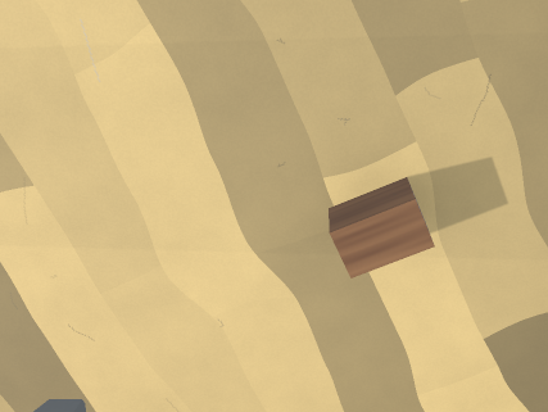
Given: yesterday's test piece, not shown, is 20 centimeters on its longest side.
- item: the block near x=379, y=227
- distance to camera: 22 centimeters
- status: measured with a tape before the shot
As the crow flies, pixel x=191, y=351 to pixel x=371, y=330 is 7.8 centimeters.
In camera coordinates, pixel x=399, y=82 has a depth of 22.2 centimeters.
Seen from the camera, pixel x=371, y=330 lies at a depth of 26.3 centimeters.
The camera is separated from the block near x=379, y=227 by 22 centimeters.
